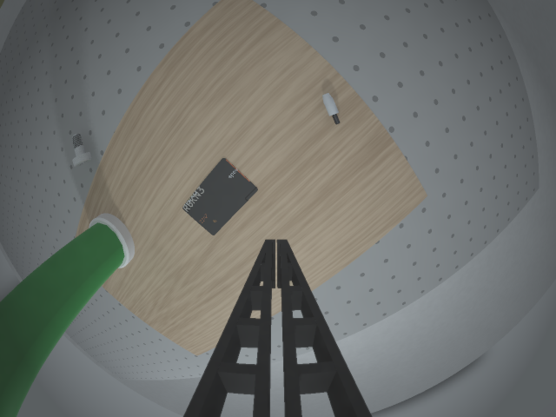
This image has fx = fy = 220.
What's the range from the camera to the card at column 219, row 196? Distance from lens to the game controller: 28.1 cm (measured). About 24.5 cm
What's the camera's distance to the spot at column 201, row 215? About 25.4 cm
